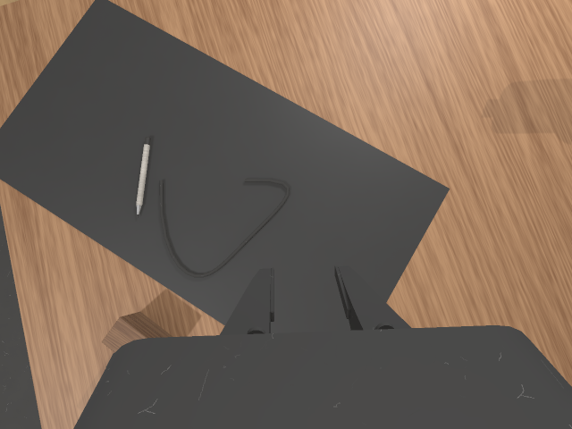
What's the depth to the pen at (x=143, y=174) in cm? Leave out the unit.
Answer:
46
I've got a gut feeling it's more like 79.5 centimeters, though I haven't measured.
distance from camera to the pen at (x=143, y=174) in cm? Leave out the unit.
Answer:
46
